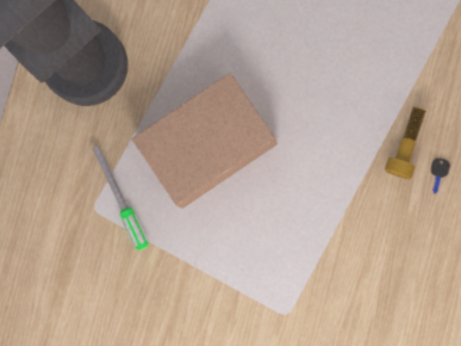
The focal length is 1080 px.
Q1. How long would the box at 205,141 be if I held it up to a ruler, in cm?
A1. It measures roughly 12.3 cm.

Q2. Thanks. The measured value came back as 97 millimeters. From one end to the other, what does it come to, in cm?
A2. 9.7 cm end to end.

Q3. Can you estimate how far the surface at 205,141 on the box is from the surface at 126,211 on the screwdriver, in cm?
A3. Straight line: 9.3 cm.

